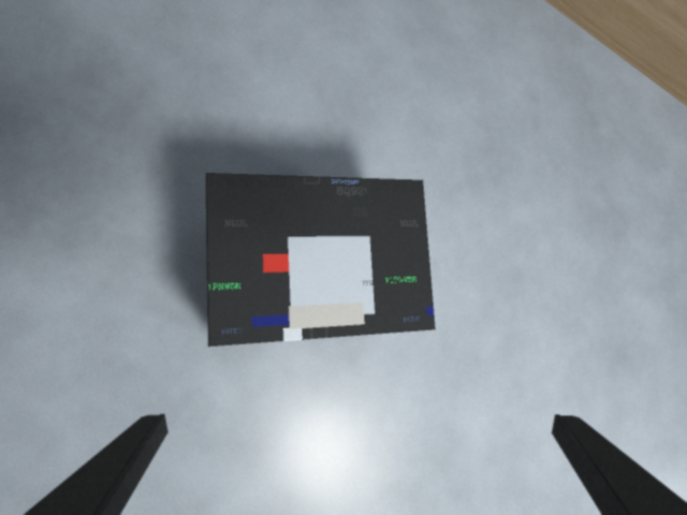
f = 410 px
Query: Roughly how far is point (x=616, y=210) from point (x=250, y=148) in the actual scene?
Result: around 11.7 inches
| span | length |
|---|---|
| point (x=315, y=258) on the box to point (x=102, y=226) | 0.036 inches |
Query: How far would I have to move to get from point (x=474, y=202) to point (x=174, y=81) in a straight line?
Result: around 8.7 inches
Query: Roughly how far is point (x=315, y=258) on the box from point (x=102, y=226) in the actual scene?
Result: Roughly 5.3 inches. The 0.036 inches figure must have the wrong number or unit.
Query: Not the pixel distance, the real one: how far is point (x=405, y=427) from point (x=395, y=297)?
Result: around 4.6 inches
